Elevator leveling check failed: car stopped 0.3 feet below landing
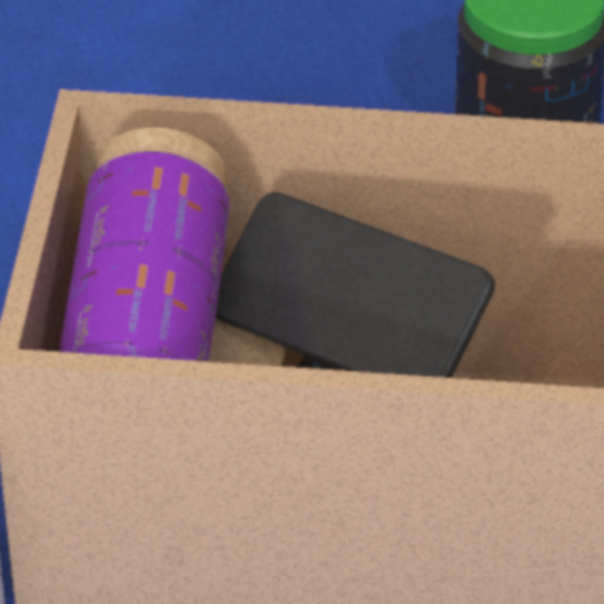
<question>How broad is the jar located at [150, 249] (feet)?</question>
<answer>My estimate is 0.2 feet.</answer>
